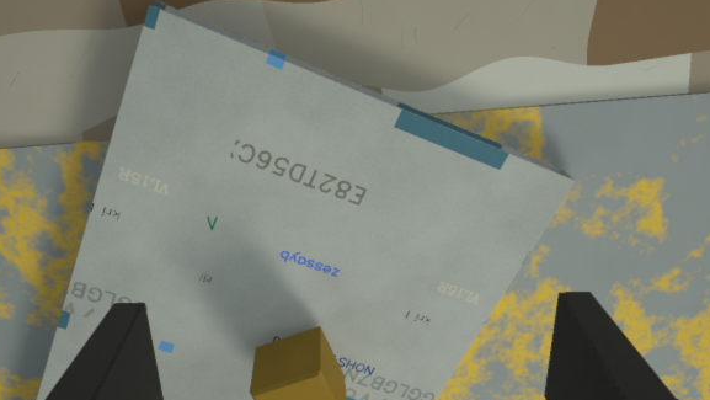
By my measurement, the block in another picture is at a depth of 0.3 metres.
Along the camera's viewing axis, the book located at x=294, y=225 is 0.23 metres out.
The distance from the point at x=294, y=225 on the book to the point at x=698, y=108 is 0.16 metres.
